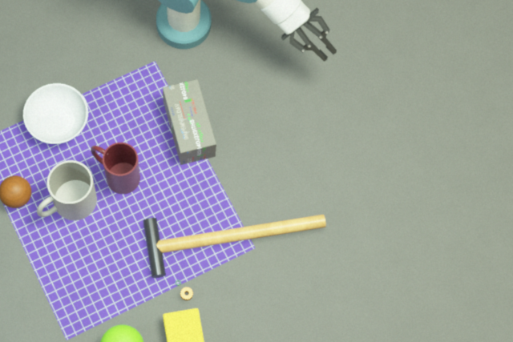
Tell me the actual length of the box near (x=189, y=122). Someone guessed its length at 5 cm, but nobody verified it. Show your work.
Distance from the camera ~ 215.3 cm
Opposite edges: (178, 84), (199, 159)
Span in pixels = sqrt((199 - 178)**2 + (159 - 84)**2) = 78 px
Focal length ~ 1130 px
Actual span = distance from the camera * span in pixels / focal length = 215.3 * 78 / 1130 = 14.9 cm
